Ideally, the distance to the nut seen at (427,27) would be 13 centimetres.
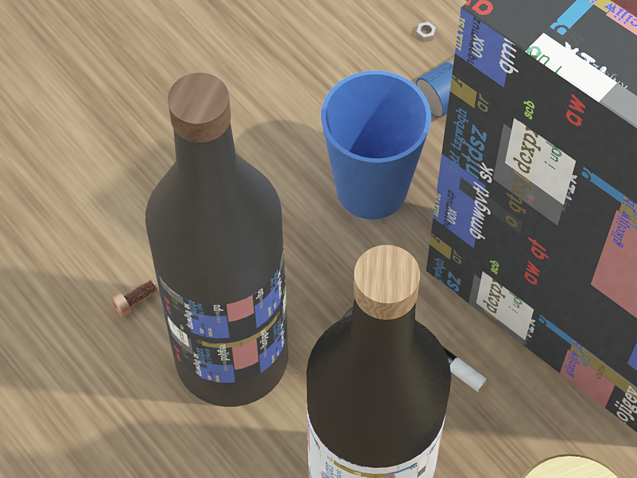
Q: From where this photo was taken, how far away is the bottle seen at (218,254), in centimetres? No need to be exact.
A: 80
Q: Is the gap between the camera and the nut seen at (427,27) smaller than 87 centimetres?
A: no
